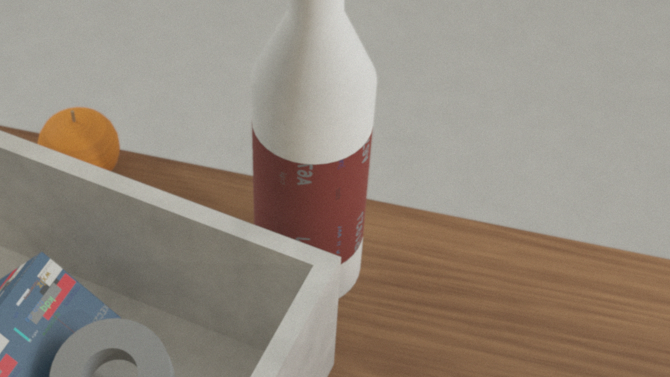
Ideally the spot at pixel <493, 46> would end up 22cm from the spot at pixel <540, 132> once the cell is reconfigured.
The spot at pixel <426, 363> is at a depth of 80cm.
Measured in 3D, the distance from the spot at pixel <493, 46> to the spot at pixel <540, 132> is 24cm.
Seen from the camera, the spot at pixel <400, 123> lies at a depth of 224cm.
